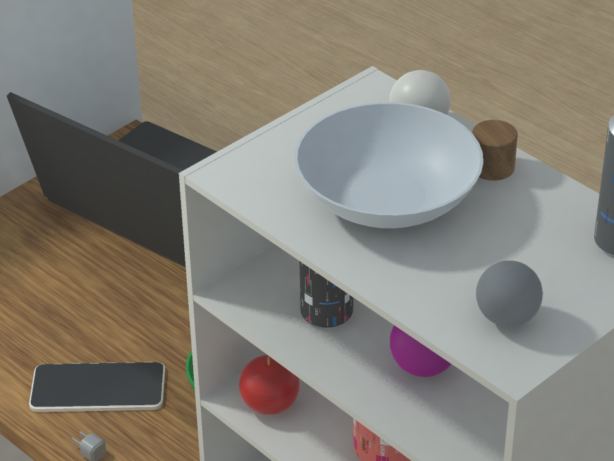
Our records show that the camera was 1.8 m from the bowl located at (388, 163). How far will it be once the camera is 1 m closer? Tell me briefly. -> That comes to 0.8 m.
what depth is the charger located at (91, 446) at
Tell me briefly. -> The camera is 2.16 m from the charger located at (91, 446).
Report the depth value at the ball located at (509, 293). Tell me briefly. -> 1.56 m from the camera.
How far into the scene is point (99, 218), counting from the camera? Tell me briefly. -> It's 2.53 m away.
